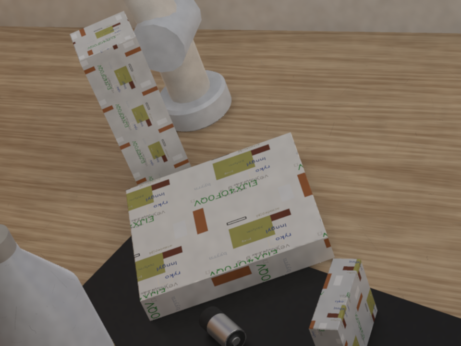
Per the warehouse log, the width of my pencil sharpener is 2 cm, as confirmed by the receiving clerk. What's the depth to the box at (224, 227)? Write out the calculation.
Real size: about 20.9 cm
Edge pixels: (134, 256), (312, 194)
Size in the image = sqrt((312 - 134)^2 + (256 - 194)^2) = 188 px
Focal length: about 1120 px
Depth = focal length * real size / size in the image = 1120 * 20.9 / 188 = 124.5 cm
